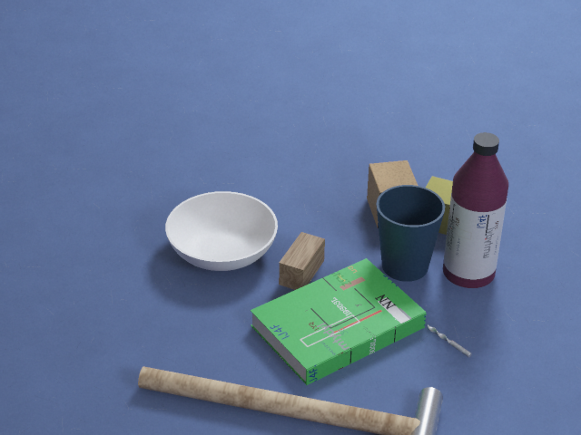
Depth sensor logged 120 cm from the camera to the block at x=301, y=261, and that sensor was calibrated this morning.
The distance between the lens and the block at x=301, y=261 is 120 cm.
